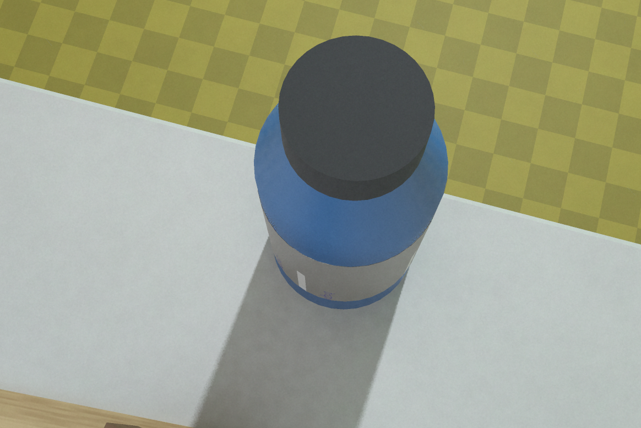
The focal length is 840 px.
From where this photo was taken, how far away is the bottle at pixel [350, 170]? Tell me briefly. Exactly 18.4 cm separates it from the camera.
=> 18.4 cm from the camera.
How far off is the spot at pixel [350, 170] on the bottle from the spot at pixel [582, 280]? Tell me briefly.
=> I get 15.3 cm.
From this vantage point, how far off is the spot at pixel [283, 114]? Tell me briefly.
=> The camera is 18.8 cm from the spot at pixel [283, 114].
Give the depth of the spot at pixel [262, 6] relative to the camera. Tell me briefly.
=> 127.8 cm.
